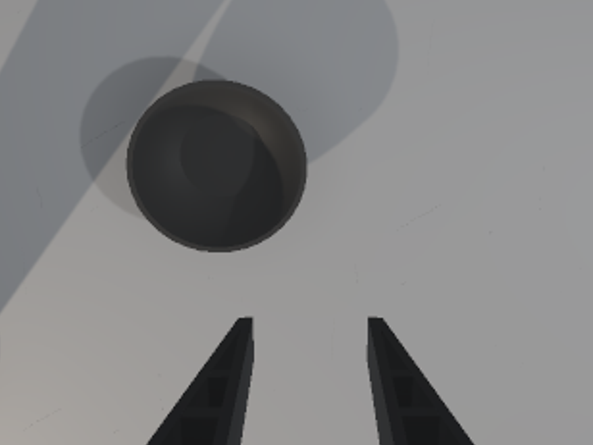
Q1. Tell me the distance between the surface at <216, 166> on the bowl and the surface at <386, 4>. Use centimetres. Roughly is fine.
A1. Approximately 13 cm

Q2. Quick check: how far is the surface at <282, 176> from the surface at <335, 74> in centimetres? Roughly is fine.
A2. Approximately 7 cm

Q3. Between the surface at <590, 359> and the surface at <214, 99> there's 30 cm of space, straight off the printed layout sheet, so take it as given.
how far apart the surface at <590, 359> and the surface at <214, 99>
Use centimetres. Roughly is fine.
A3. 30 cm

